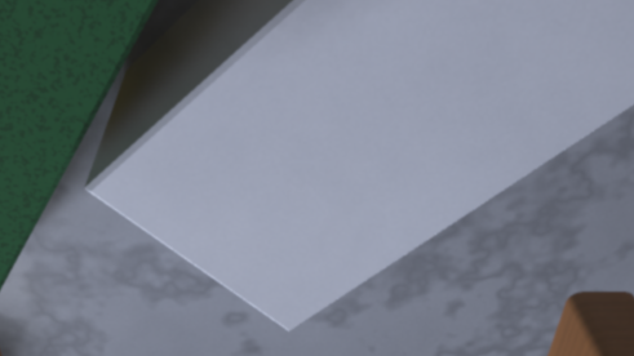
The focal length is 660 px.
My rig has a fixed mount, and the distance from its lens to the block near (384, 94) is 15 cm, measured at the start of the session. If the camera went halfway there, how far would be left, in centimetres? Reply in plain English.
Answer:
Going by the figure you gave, it's 7.5 centimeters.
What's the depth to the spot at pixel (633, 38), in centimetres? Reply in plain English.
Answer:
Depth: 14.7 centimeters.
